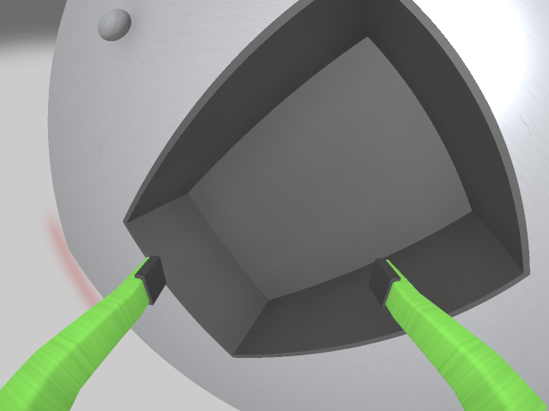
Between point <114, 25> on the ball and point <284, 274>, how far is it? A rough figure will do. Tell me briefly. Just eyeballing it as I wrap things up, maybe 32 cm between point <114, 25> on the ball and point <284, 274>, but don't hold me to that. Around 33 cm.
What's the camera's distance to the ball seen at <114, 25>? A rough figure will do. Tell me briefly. The ball seen at <114, 25> sits about 14 cm away.
